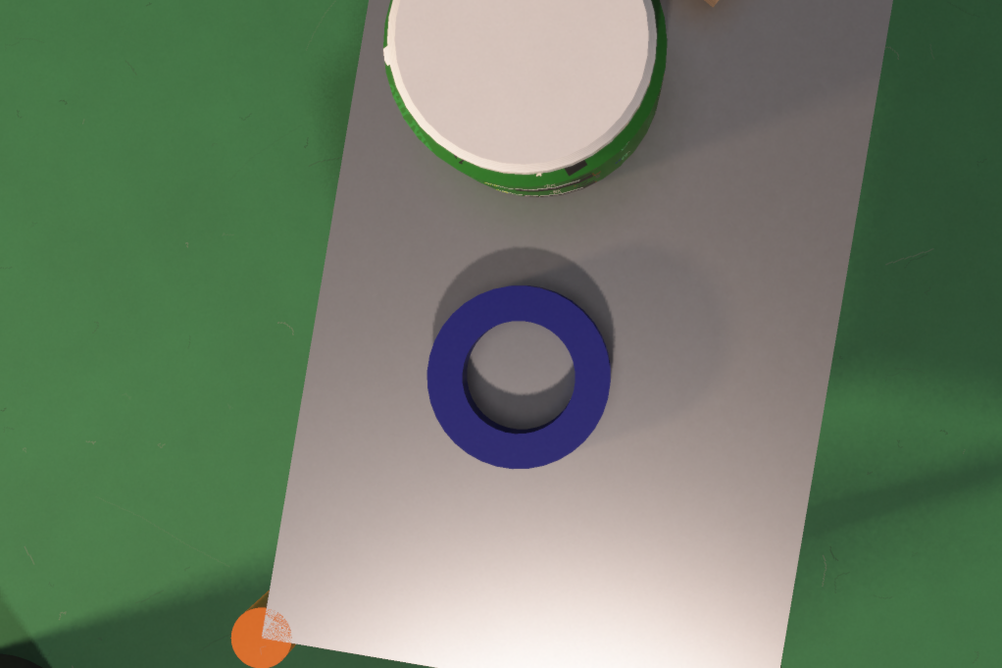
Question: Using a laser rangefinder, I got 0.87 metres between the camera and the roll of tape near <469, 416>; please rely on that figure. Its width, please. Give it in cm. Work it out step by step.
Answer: Depth = 87.0 cm, as given
Opposite edges: (427, 377), (610, 377)
Size in the image = 610 - 427 = 183 px
Focal length ≈ 2330 px
Actual size = depth · size in the image / focal length = 87.0 · 183 / 2330 = 6.8 cm
